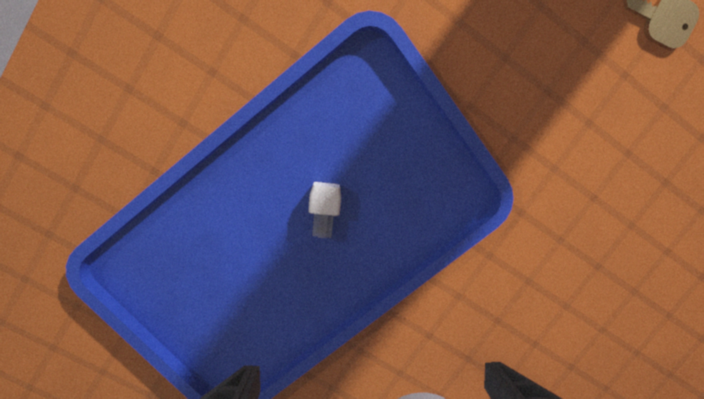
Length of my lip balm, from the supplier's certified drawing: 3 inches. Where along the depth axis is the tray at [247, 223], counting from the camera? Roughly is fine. 9 inches
